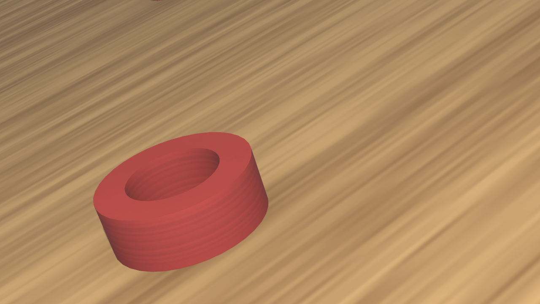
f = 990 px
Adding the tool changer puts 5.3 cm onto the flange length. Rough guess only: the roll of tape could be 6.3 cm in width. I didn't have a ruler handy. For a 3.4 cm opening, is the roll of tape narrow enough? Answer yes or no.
no
